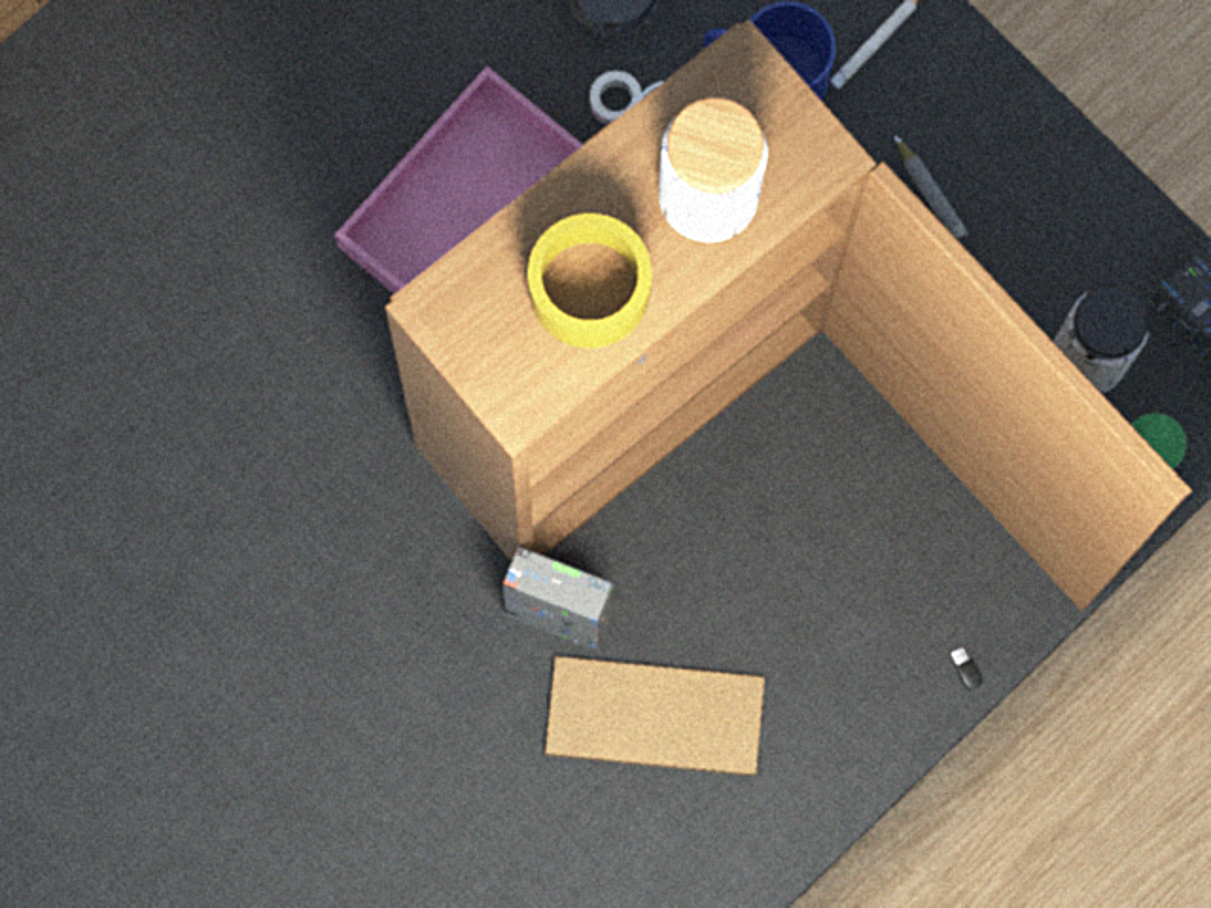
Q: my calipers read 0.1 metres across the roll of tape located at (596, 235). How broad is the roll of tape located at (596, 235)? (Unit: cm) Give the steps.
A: True size = 10.0 cm, as given
There's nothing to calculate: the width is 10.0 cm.
